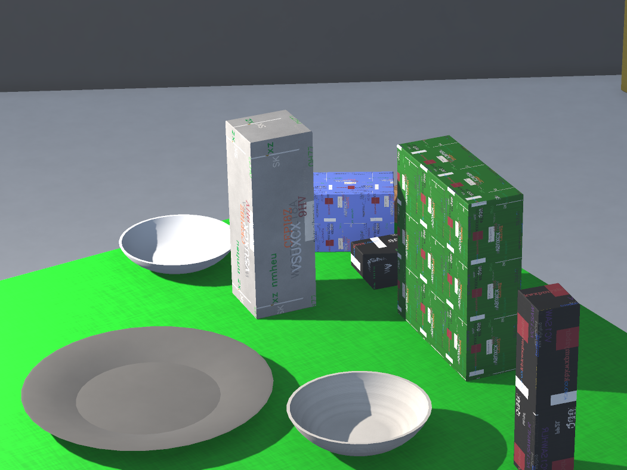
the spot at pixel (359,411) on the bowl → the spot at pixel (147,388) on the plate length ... 0.22 m.
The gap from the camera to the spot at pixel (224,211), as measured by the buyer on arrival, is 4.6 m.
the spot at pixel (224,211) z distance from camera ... 4.6 m.
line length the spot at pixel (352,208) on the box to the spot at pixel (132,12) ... 2.94 m.
